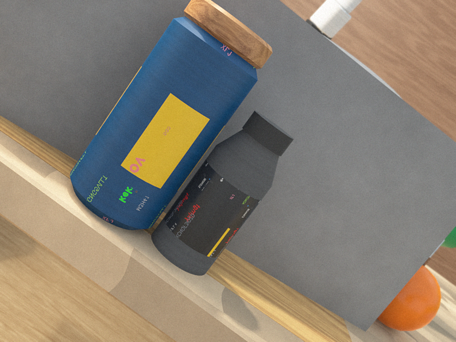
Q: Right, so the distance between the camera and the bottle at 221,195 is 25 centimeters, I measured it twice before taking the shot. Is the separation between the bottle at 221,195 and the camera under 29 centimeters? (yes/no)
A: Yes.
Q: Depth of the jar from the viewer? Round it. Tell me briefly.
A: The depth is 23 centimeters.
